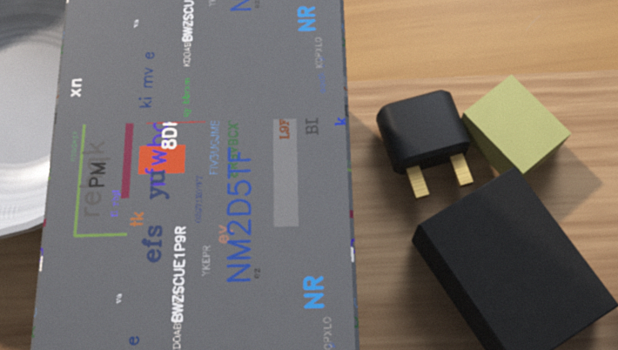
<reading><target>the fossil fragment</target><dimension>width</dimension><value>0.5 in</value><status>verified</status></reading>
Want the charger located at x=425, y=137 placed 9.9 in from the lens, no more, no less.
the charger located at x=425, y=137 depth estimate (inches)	13.6
